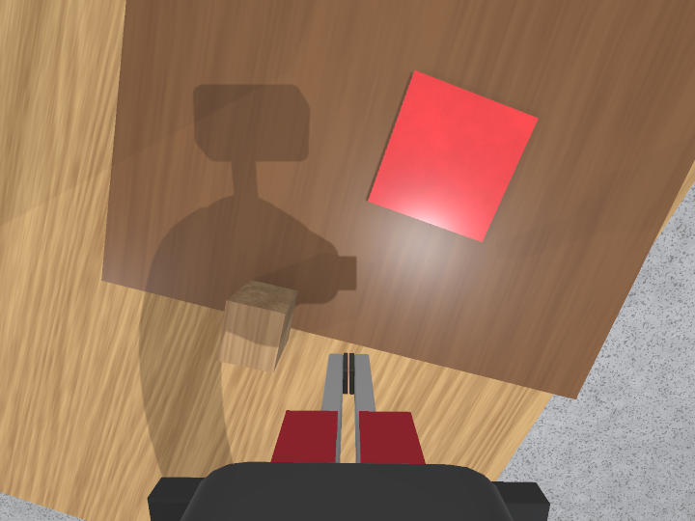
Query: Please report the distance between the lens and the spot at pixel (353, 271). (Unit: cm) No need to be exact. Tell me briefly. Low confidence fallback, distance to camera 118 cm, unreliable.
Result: It's 22 cm away.
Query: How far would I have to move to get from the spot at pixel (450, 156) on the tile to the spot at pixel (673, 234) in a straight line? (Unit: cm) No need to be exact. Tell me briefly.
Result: It comes to 114 cm.
